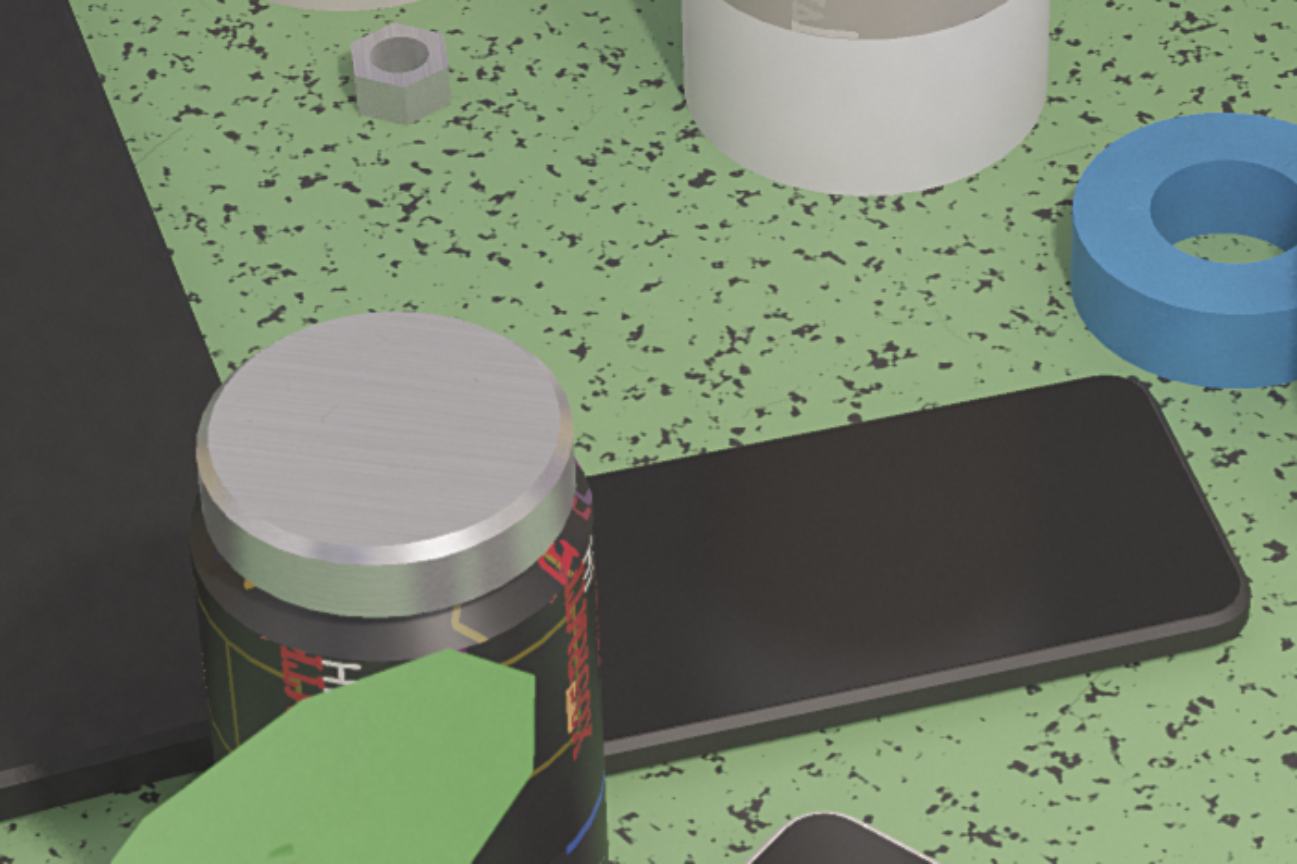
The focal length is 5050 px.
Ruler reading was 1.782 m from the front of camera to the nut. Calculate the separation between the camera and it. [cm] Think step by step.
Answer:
Depth = 178.2 cm (your figure)
There's nothing to calculate: the depth is 178.2 cm.
